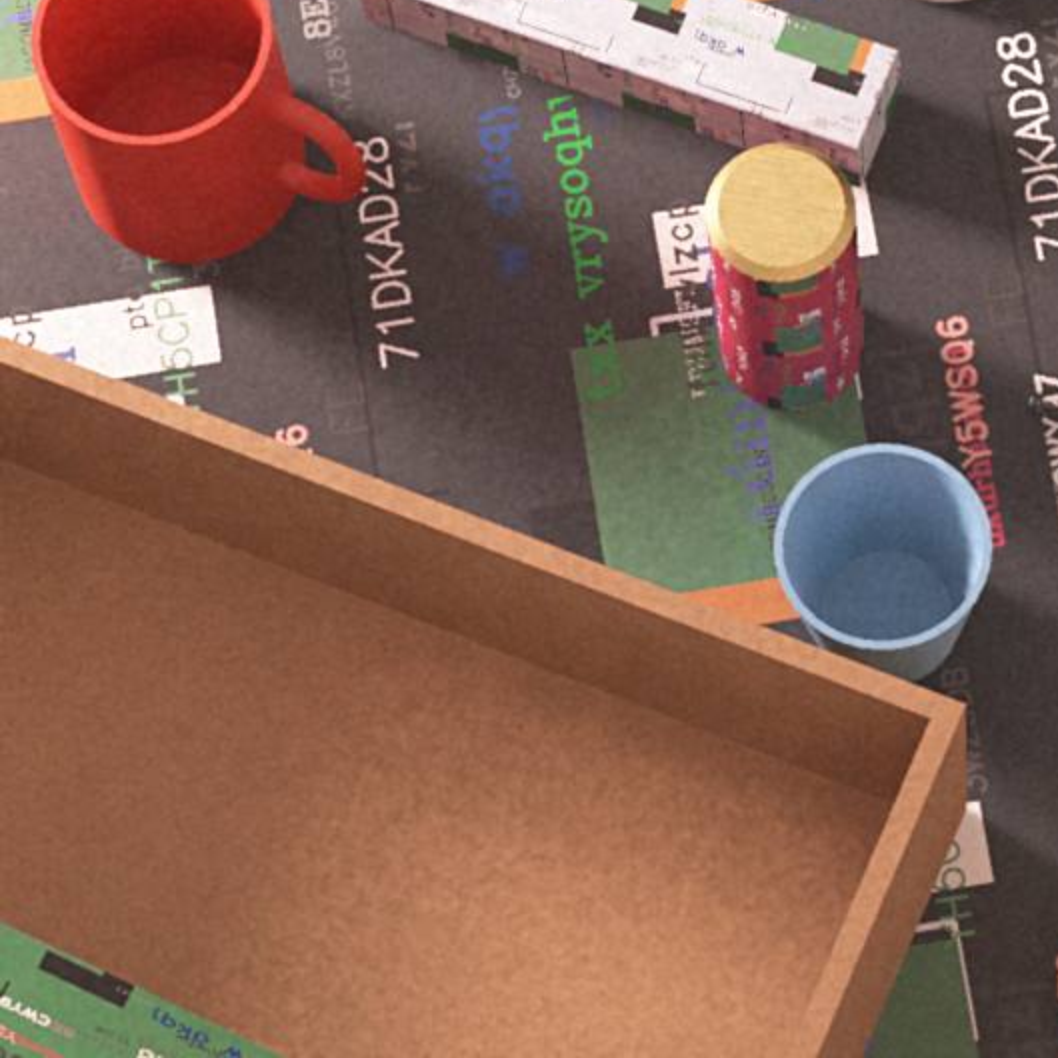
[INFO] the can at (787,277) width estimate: 0.05 metres
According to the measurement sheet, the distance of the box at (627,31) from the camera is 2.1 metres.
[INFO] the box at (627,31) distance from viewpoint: 2.1 metres
